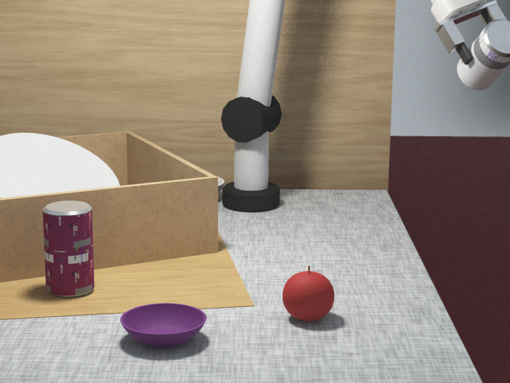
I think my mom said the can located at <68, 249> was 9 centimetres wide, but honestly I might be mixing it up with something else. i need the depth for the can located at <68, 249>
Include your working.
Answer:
True span ≈ 6.5 cm
Edges: (44, 250), (92, 248)
Span in pixels = √((92 - 44)² + (250 - 248)²) = 48 px
Focal length ≈ 1050 px
Distance = focal length · true span / span in pixels = 1050 · 6.5 / 48 = 142.2 cm
